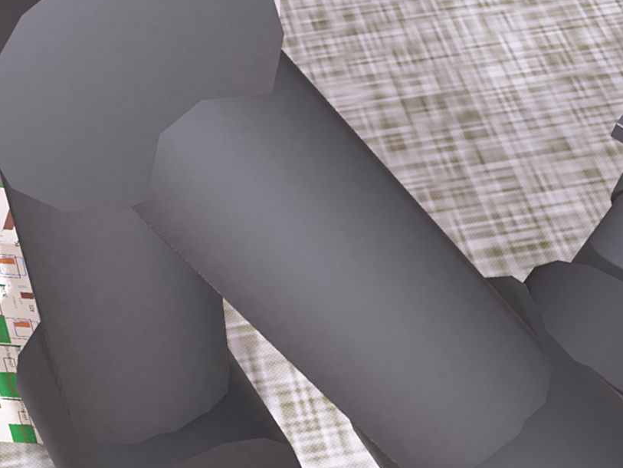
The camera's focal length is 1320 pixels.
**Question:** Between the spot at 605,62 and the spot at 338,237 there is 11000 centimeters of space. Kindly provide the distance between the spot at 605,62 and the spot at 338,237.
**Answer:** It looks closer to 63.6 centimeters, so I'd double-check that 11000 centimeters.

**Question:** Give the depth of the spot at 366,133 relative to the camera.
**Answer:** 95.3 centimeters.

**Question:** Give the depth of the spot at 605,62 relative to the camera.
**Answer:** 100.8 centimeters.

